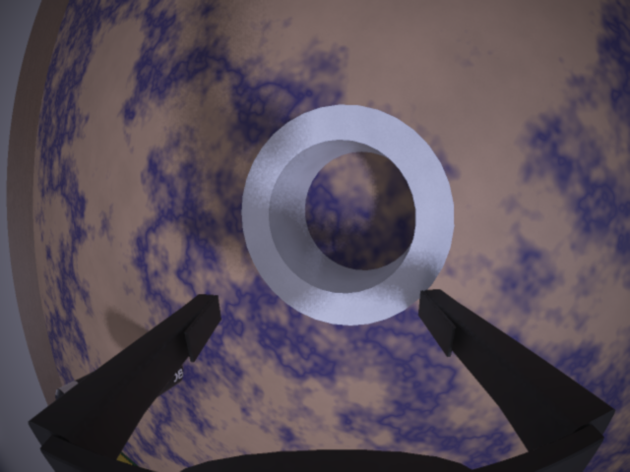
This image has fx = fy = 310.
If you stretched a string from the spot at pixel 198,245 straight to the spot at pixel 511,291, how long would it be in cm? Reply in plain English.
Around 24 cm.
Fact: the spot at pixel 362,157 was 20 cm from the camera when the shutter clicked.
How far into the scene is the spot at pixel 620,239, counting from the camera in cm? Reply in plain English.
14 cm.
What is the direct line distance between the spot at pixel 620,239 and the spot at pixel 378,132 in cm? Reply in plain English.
19 cm
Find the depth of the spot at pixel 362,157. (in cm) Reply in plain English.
According to the information above, 20 cm.
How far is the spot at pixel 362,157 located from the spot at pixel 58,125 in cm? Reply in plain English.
It comes to 52 cm.
